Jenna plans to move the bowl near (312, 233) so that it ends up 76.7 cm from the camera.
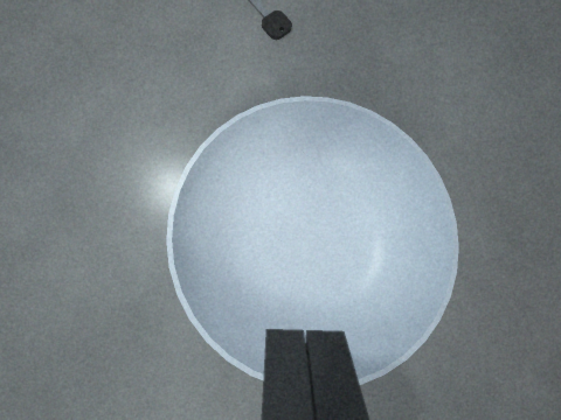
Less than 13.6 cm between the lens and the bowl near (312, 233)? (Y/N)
N

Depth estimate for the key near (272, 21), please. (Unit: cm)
24.2 cm

